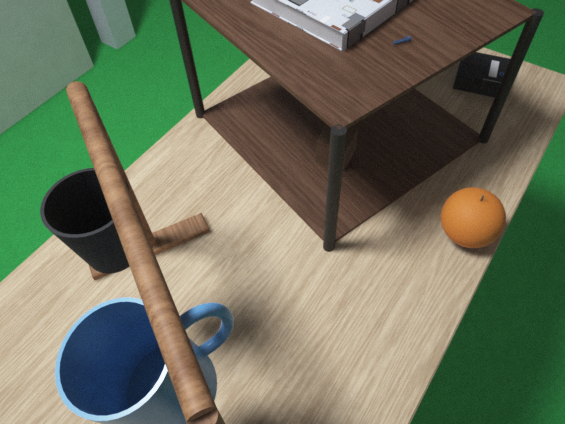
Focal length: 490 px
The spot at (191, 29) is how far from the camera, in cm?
approximately 202.1 cm
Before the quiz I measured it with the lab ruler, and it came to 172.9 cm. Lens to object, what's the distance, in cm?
172.9 cm
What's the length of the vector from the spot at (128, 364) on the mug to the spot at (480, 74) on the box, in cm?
approximately 59.6 cm
